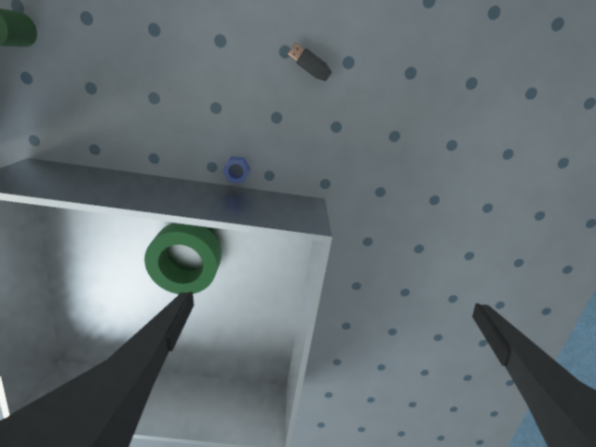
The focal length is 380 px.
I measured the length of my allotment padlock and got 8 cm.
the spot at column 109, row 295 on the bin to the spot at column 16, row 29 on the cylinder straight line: 19 cm.
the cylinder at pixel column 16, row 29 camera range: 21.2 cm.
